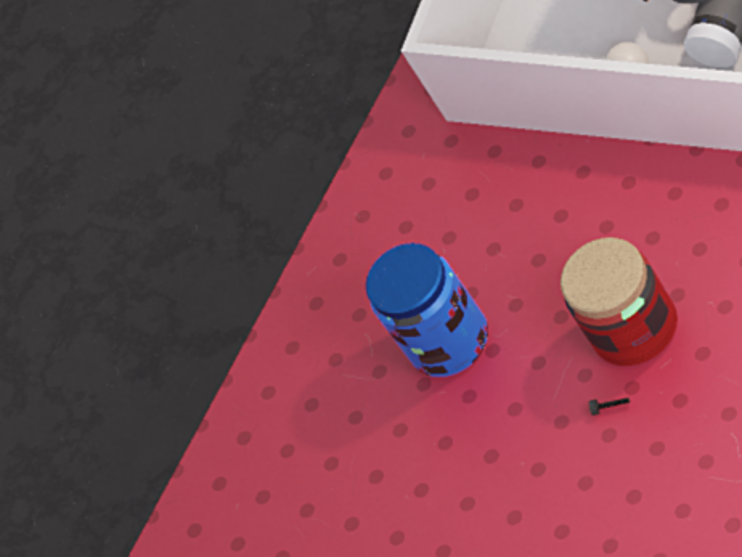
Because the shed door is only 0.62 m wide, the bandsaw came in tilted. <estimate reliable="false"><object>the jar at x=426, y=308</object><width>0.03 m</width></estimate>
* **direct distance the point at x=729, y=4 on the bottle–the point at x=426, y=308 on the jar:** 0.43 m
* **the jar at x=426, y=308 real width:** 0.08 m
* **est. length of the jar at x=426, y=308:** 0.13 m
